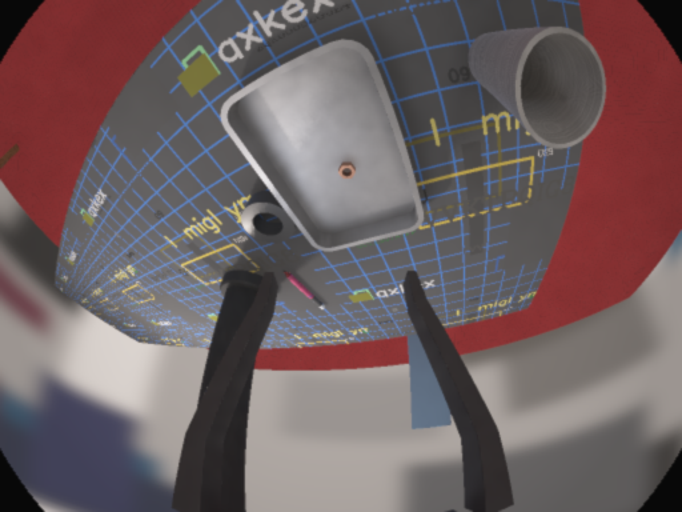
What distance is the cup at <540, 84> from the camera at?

9.7 centimeters

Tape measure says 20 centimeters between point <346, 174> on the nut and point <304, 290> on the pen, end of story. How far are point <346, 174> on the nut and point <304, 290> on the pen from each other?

20 centimeters

